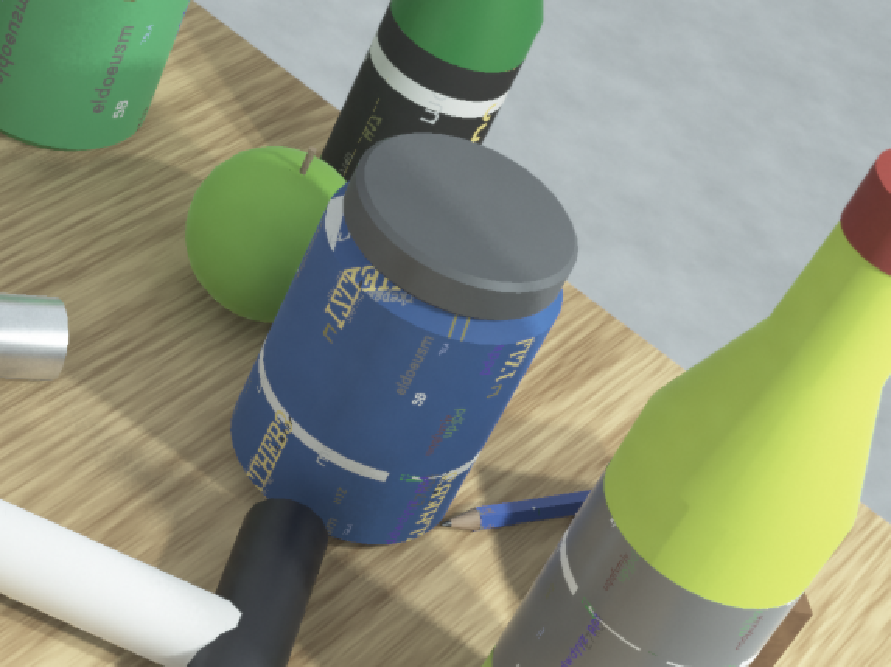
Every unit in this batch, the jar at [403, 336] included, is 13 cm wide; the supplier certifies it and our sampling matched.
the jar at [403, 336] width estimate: 13 cm
